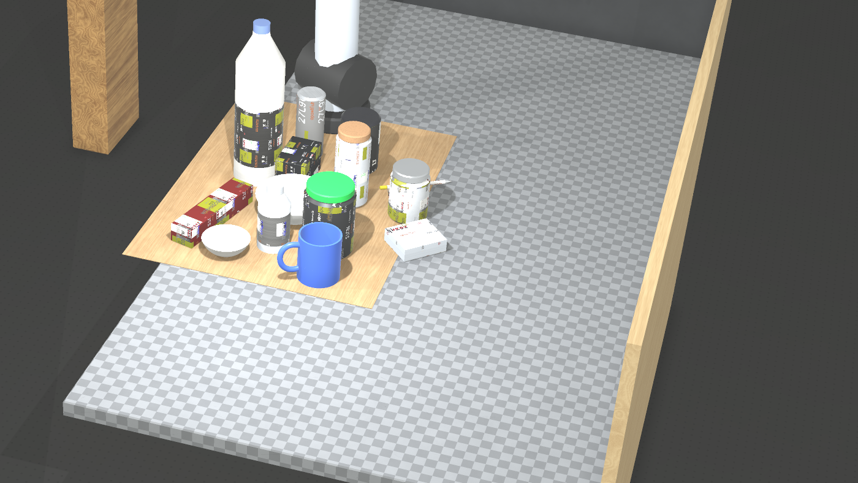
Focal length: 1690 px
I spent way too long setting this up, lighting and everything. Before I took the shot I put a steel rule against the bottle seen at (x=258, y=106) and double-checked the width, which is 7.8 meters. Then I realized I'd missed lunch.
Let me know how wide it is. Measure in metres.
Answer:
7.8 meters can't be right. It looks like about 0.09 meters.
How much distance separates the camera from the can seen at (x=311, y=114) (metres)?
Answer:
around 3.12 meters
